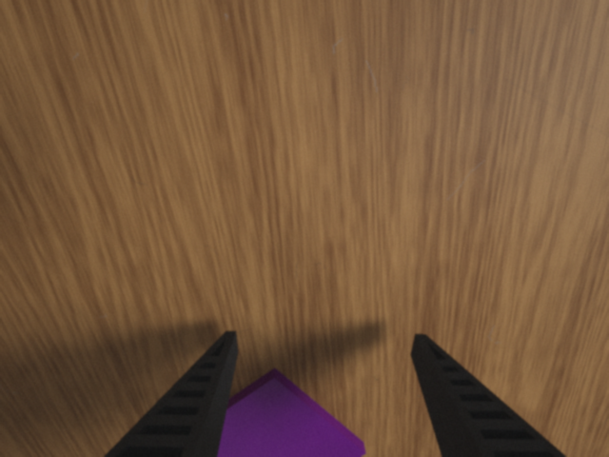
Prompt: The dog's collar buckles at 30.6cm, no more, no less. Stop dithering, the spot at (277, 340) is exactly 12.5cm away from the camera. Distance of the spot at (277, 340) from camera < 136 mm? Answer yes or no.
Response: yes

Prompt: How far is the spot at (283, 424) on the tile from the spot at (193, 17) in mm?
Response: From the spot at (283, 424) on the tile to the spot at (193, 17) it is 152 mm.

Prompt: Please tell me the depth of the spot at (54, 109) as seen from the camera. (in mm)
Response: The range from the camera to the spot at (54, 109) is 90 mm.

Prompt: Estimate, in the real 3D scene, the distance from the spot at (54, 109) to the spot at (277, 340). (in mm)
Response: Going straight from the spot at (54, 109) to the spot at (277, 340) covers 106 mm.

